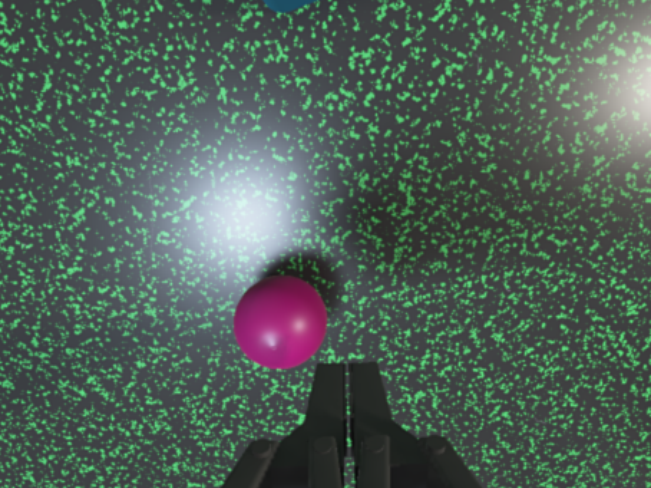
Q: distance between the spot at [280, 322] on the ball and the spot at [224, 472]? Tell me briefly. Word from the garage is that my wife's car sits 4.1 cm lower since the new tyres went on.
Around 14.6 cm.
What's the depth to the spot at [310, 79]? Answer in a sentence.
It's 16.3 cm away.
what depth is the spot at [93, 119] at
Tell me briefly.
Looks like 17.2 cm.
